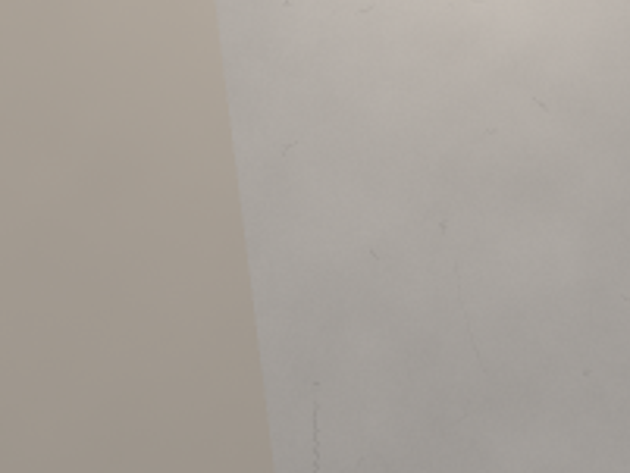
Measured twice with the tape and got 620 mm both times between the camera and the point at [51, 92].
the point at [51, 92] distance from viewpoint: 620 mm
